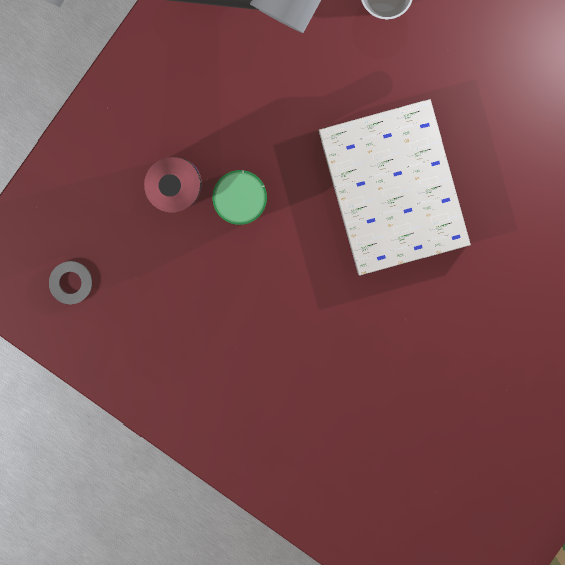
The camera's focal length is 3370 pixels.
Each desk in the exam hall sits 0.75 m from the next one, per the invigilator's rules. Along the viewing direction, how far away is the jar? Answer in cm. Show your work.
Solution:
Actual span ≈ 7.4 cm
Endpoints: (213, 197), (266, 197)
Apparent span = 266 - 213 = 53 px
Depth = focal length * actual span / apparent span = 3370 * 7.4 / 53 = 470.5 cm
